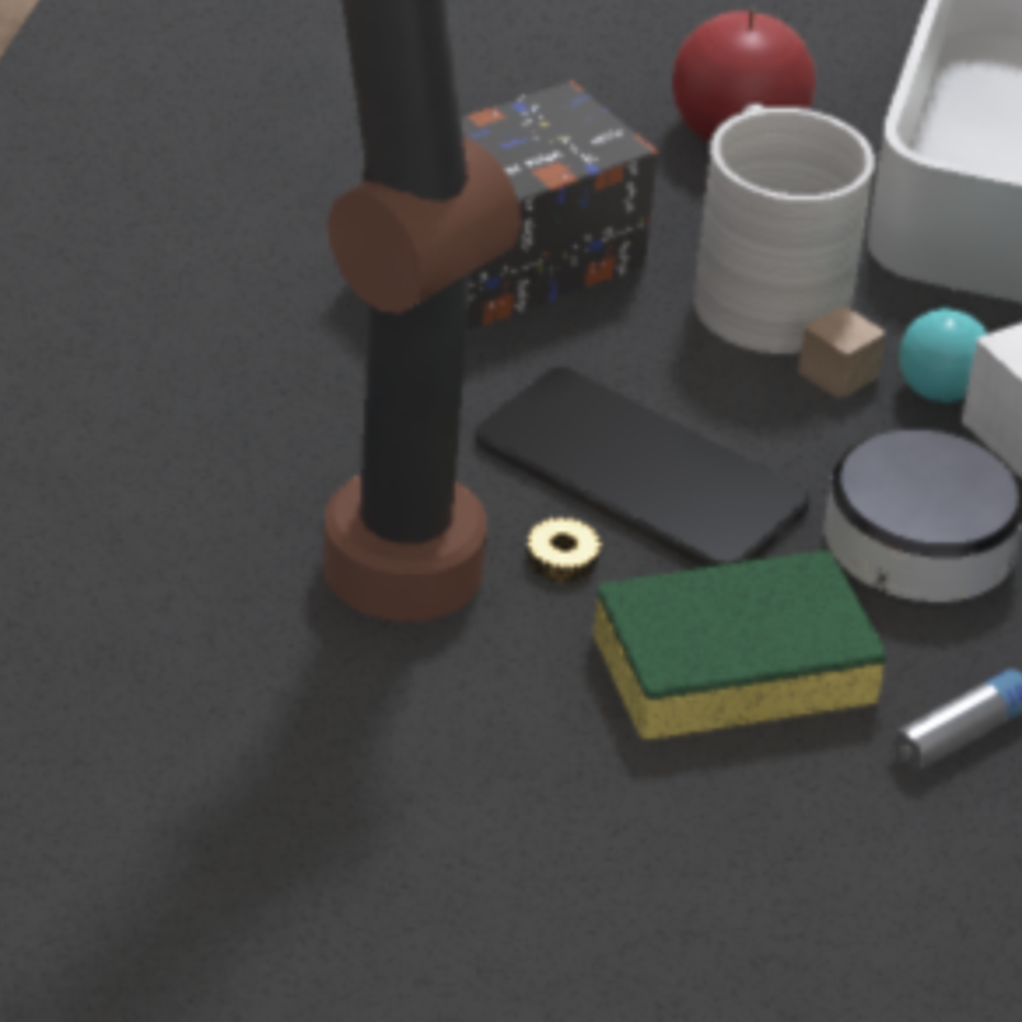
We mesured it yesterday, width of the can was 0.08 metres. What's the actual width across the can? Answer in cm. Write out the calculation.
True size ≈ 8.0 cm (from the question)
Answer: 8.0 cm
